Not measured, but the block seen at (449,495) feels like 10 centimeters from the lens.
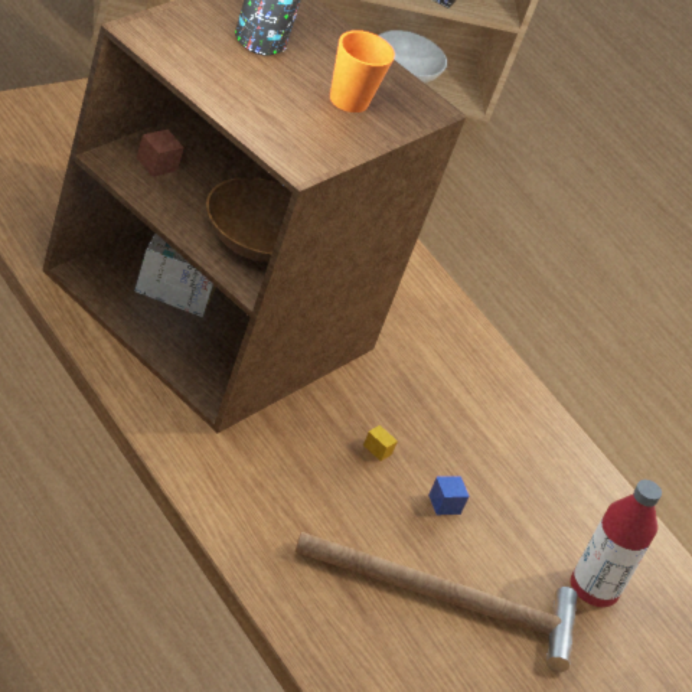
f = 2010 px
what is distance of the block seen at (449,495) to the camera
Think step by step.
True span ≈ 4.9 cm
Endpoints: (428, 495), (467, 495)
Apparent span = 467 - 428 = 39 px
Depth = focal length · true span / apparent span = 2010 · 4.9 / 39 = 252.5 cm
